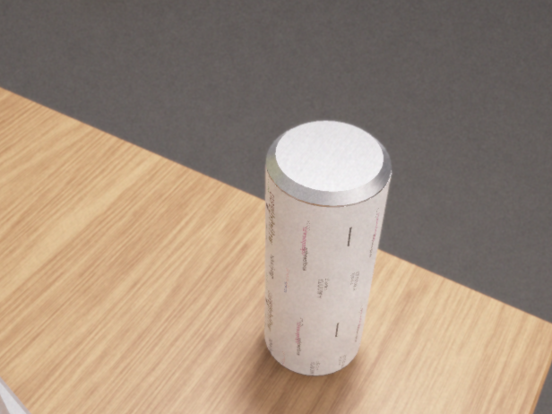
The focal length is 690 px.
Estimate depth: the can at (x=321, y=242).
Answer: roughly 29 cm
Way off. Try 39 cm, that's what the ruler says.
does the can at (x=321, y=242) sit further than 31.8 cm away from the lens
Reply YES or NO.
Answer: YES
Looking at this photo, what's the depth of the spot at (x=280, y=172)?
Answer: roughly 38.1 cm
